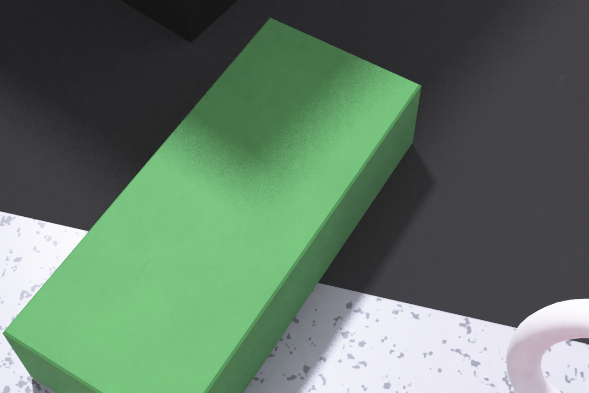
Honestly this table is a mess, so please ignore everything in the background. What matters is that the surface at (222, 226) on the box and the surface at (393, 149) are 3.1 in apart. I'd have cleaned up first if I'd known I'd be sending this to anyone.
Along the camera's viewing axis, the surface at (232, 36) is 16.4 in out.
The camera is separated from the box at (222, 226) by 12.6 in.
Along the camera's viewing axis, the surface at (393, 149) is 14.1 in out.
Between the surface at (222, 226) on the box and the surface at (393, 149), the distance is 3.1 in.
